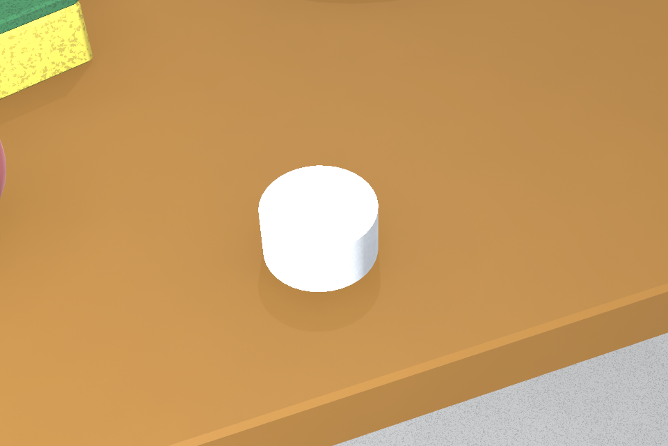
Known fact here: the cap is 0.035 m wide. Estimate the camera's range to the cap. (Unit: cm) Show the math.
Real span = 3.5 cm, as given
Edge pixels: (261, 231), (378, 226)
Span in pixels = sqrt((378 - 261)**2 + (231 - 226)**2) = 117 px
Focal length ~ 1070 px
Distance = focal length * real span / span in pixels = 1070 * 3.5 / 117 = 32.0 cm
